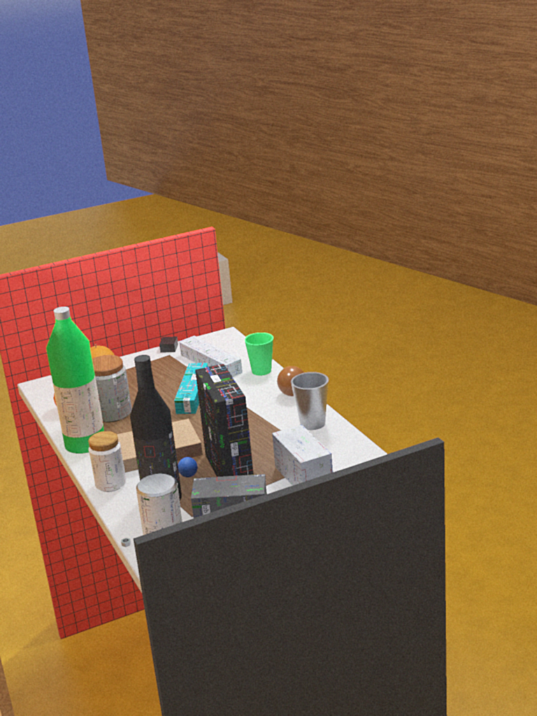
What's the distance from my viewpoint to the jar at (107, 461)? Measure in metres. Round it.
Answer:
2.1
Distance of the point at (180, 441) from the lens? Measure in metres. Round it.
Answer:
2.2
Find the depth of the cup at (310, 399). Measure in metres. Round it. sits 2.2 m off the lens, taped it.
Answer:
2.2
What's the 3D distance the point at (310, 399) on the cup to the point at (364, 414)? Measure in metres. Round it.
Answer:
1.9
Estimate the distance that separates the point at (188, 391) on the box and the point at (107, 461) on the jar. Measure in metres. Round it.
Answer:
0.4
